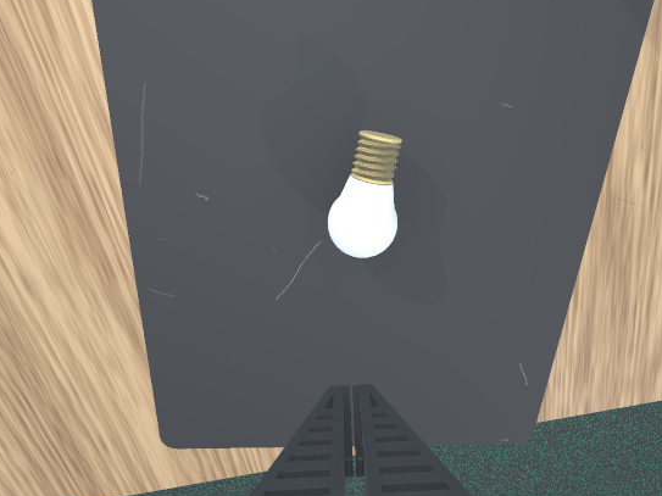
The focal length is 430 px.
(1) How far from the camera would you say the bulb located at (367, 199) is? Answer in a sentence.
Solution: The bulb located at (367, 199) sits 16.1 cm from the camera.
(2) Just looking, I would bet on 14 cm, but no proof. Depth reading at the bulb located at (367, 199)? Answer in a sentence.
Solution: The distance from the camera to the bulb located at (367, 199) is 16.1 cm.
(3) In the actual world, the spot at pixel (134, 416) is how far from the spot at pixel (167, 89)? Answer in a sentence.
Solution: The straight-line distance between the spot at pixel (134, 416) and the spot at pixel (167, 89) is 16.2 cm.
